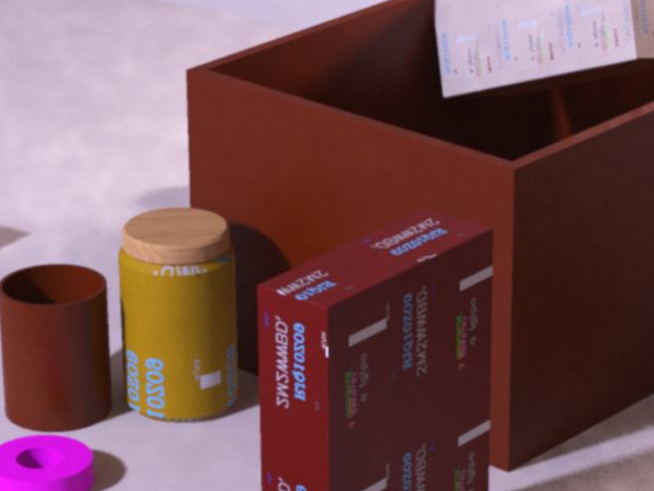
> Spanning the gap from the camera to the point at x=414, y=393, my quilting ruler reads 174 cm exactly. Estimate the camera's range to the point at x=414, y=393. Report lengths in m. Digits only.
1.74
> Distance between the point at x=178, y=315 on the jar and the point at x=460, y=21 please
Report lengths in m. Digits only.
0.37
